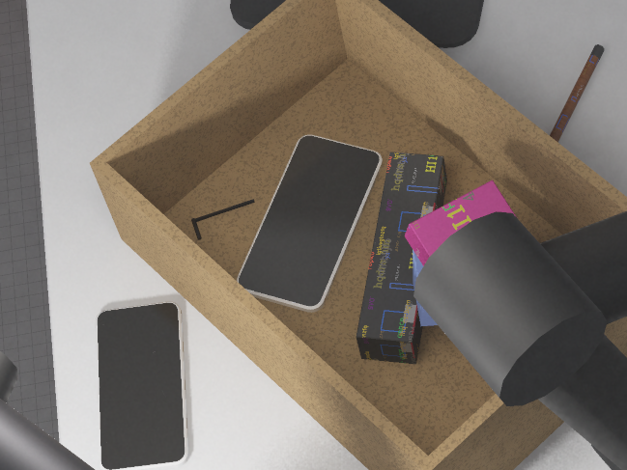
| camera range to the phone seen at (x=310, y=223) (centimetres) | 173.4 |
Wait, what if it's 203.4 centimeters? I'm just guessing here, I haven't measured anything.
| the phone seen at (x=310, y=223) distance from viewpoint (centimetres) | 173.4 |
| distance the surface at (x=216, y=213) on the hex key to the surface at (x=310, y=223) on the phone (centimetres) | 8.1 |
